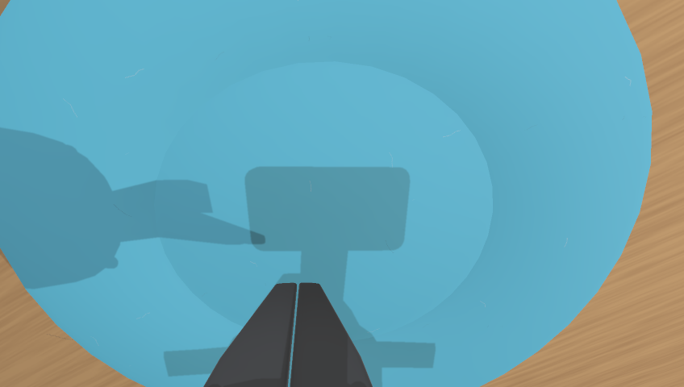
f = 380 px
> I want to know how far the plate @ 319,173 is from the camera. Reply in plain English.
Somewhere near 12.7 centimeters.
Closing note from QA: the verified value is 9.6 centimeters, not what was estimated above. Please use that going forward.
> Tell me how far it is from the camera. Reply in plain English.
9.6 centimeters, going by the figure you gave.
